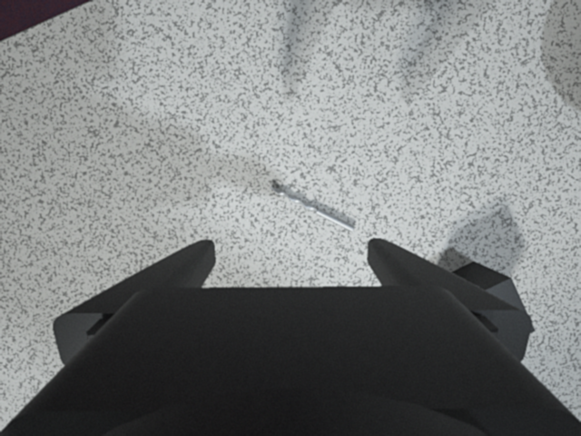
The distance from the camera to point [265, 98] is 0.197 m.
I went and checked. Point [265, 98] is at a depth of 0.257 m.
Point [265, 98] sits 0.257 m from the camera.
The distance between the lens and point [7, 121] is 0.261 m.
